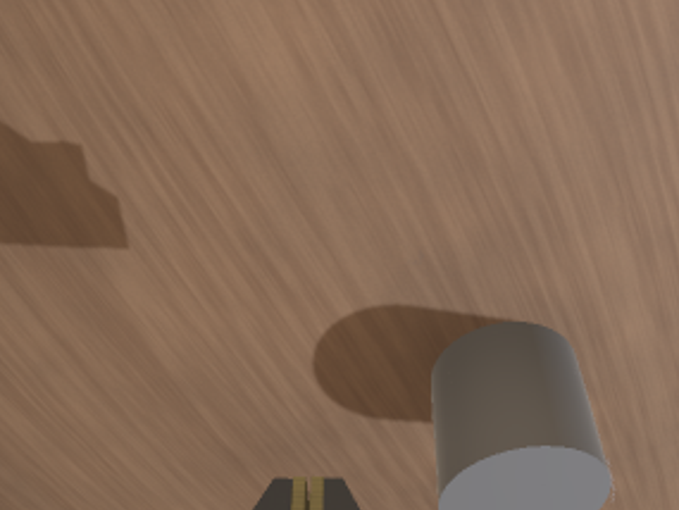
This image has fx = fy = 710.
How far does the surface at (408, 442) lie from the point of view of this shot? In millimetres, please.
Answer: 224 mm
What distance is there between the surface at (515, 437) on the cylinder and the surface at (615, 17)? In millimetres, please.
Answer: 98 mm
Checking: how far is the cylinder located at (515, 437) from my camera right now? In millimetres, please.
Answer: 160 mm
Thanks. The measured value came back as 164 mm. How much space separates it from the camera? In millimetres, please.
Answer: 164 mm
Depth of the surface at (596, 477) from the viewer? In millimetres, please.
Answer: 168 mm
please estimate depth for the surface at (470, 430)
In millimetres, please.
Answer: 173 mm
